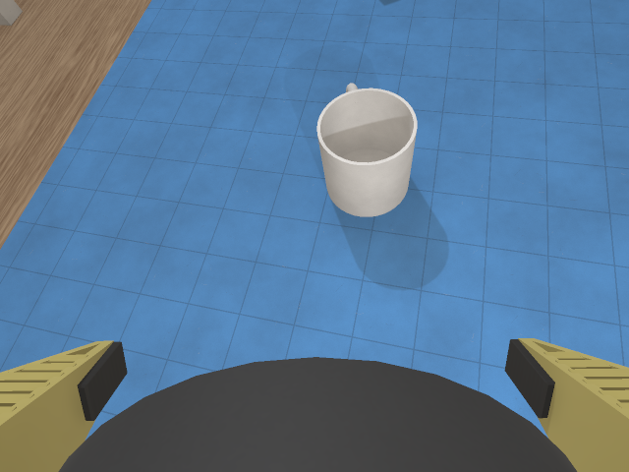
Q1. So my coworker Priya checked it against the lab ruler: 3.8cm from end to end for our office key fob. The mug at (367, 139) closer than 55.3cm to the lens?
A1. Yes.

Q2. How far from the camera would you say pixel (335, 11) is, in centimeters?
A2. 56.7cm.

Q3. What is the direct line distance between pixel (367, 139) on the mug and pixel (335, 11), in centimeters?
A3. 25.4cm.

